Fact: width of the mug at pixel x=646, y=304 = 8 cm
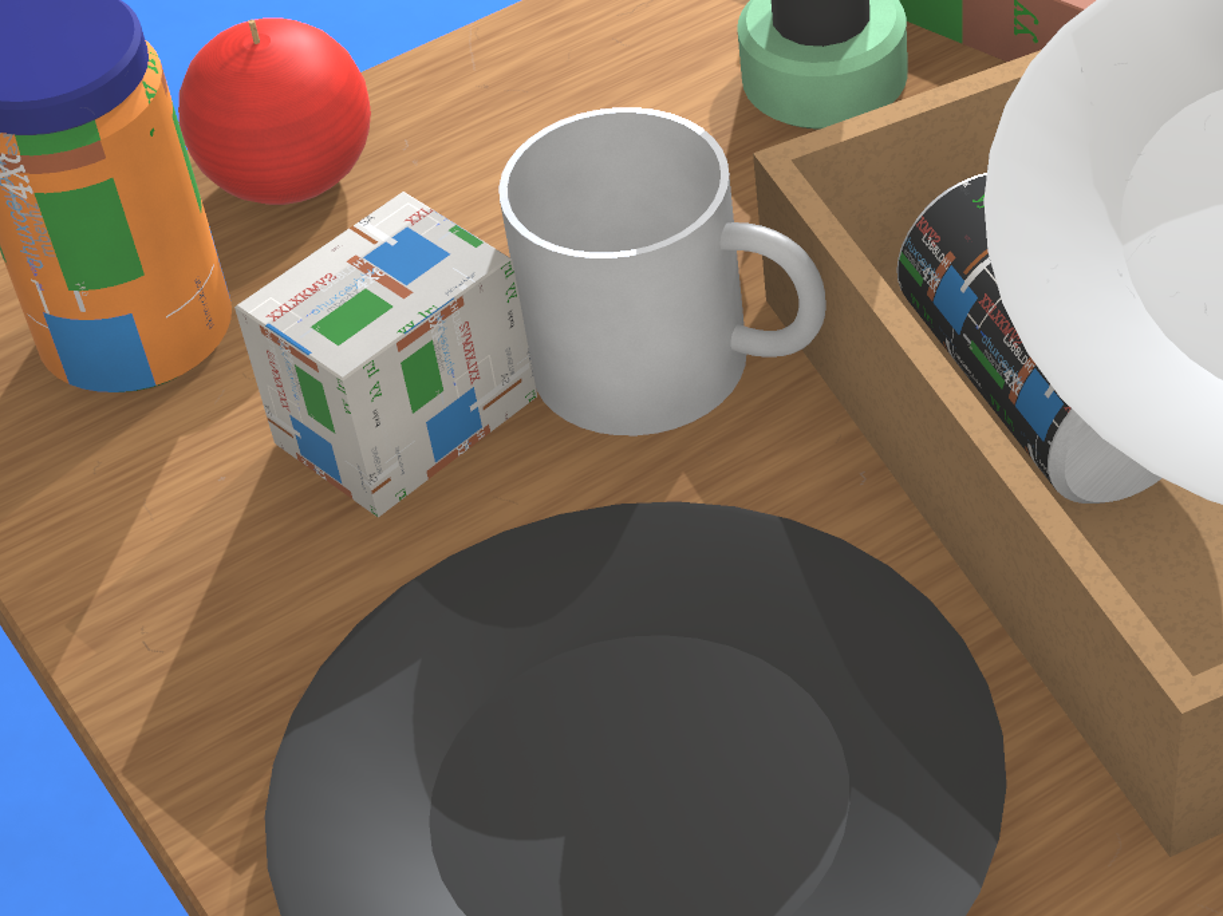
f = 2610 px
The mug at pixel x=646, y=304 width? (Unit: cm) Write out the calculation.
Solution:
Physical span = 8.0 cm (as stated)
So the width is 8.0 cm.
